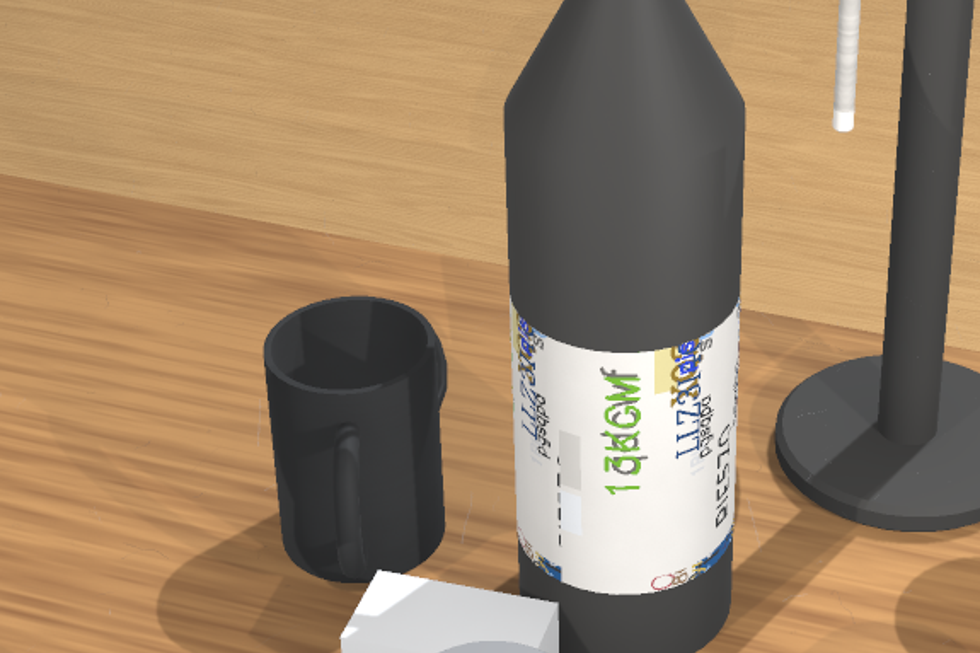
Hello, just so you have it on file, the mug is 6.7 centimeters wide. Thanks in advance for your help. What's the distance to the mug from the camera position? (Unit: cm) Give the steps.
Real size = 6.7 cm (given)
Opposite edges: (273, 444), (438, 435)
Size in pixels = sqrt((438 - 273)^2 + (444 - 435)^2) = 165 px
Focal length ≈ 2210 px
Depth = focal length * real size / size in pixels = 2210 * 6.7 / 165 = 89.7 cm
